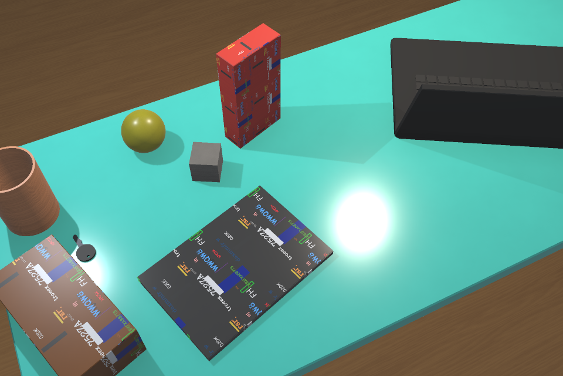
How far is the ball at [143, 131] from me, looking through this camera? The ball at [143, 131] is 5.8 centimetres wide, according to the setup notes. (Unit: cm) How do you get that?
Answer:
Physical size ≈ 5.8 cm (given)
Edge pixels: (127, 146), (158, 116)
Apparent size = √((158 − 127)² + (146 − 116)²) = 43 px
Focal length ≈ 590 px
Depth = focal length × physical size ÷ apparent size = 590 × 5.8 ÷ 43 = 79.6 cm
